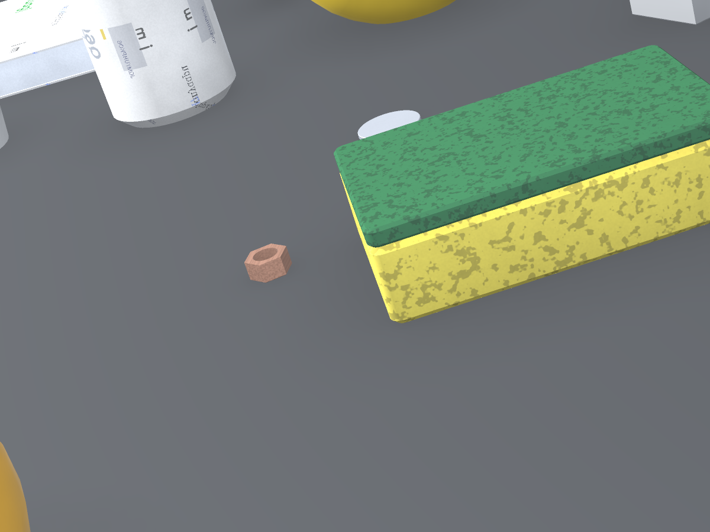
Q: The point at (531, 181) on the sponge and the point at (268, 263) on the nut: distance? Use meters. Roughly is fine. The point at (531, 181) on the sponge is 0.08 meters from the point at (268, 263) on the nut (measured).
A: 0.08 meters.
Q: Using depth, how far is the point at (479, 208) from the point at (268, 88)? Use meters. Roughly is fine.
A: About 0.21 meters.
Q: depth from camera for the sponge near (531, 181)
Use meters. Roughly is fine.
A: About 0.29 meters.
